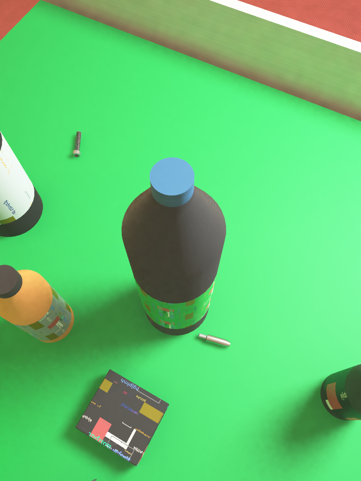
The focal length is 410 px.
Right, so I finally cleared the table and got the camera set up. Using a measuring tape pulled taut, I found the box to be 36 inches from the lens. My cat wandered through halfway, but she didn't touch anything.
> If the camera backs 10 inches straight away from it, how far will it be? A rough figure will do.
That would be 46 inches.
